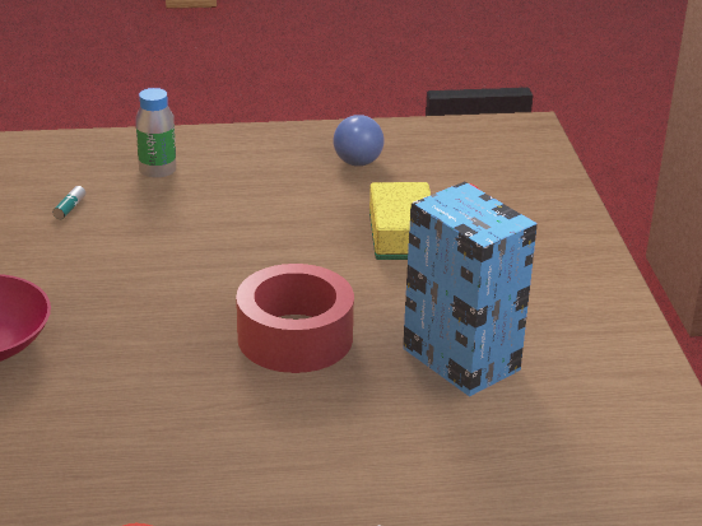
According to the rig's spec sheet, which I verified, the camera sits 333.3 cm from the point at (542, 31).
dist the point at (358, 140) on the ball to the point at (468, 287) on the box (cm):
32.8
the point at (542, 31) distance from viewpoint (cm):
333.3
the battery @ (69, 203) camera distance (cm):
119.7
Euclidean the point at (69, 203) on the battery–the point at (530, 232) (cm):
43.6
